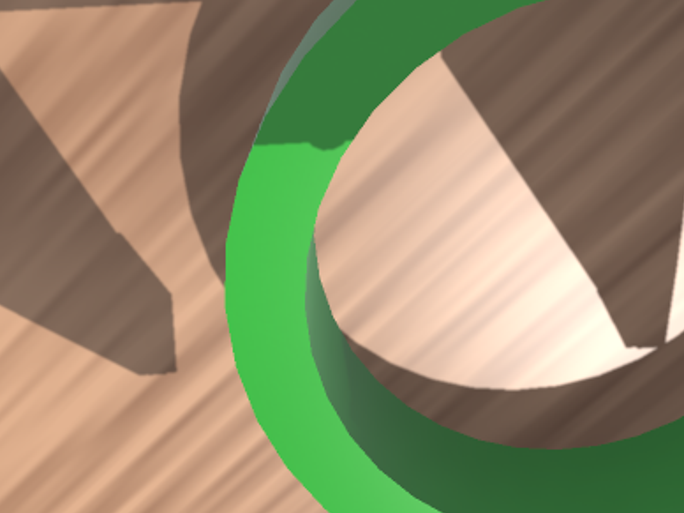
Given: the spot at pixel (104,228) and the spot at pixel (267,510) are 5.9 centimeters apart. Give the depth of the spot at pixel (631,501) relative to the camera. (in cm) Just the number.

15.4

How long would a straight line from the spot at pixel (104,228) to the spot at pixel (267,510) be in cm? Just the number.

5.9

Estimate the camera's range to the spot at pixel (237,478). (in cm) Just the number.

17.5

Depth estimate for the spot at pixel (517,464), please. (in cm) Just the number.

16.6

